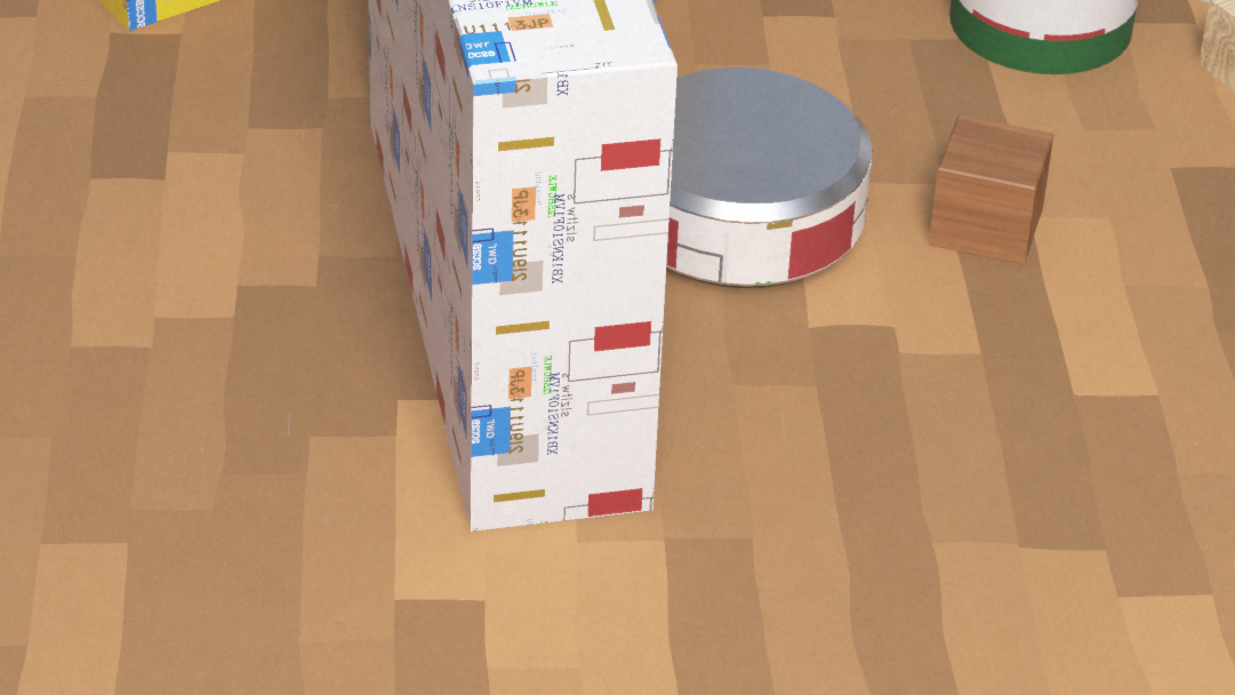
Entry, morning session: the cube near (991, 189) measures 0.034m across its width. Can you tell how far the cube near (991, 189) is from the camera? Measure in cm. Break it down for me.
Actual size ≈ 3.4 cm (given)
Opposite edges: (936, 178), (1043, 199)
Size in pixels = √((1043 − 936)² + (199 − 178)²) = 109 px
Focal length ≈ 3140 px
Distance = focal length × actual size / size in pixels = 3140 × 3.4 / 109 = 97.9 cm
